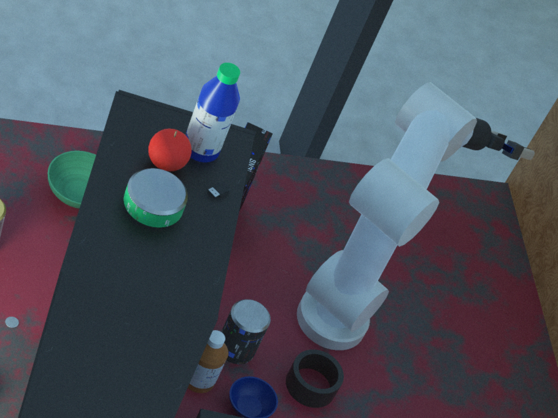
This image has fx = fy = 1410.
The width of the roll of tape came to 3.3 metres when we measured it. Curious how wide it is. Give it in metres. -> It looks closer to 0.09 metres, so I'd double-check that 3.3 metres.
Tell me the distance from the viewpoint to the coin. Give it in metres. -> It's roughly 2.54 metres from the lens.
